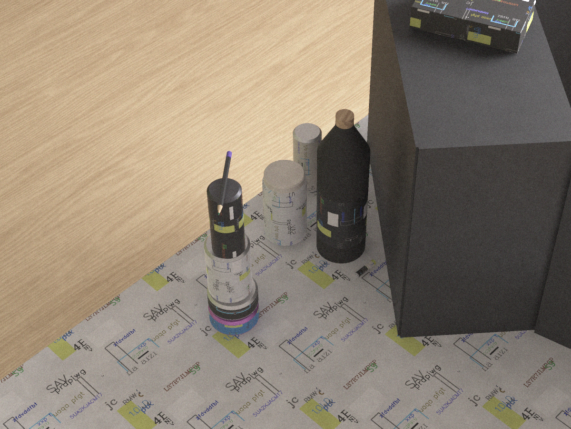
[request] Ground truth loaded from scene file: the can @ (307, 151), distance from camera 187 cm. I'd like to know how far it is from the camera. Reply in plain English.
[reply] It's 187 cm, as stated.
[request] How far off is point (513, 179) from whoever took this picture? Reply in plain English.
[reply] 149 cm.
